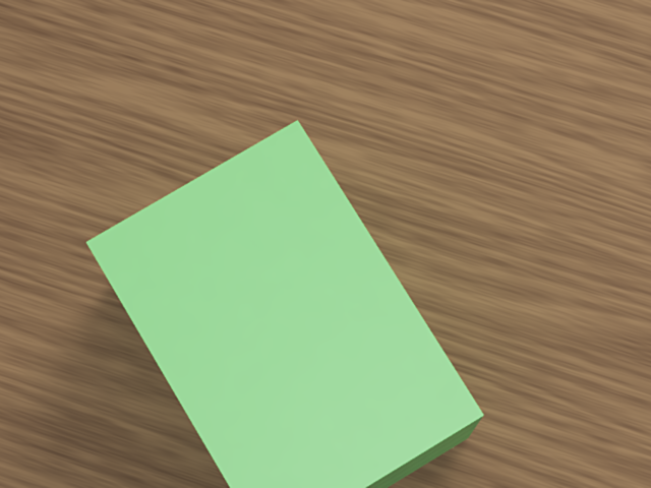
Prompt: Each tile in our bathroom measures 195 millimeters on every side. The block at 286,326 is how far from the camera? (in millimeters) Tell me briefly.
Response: About 331 millimeters from the camera.

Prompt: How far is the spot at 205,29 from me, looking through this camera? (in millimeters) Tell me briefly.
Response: 388 millimeters or so.

